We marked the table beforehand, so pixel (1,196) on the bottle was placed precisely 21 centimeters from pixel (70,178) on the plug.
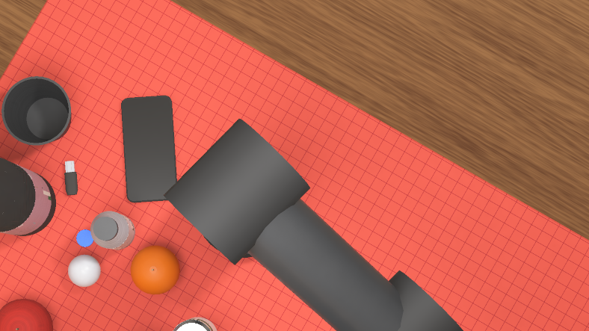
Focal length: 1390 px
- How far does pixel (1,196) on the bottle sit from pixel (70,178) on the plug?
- I get 21 centimeters.
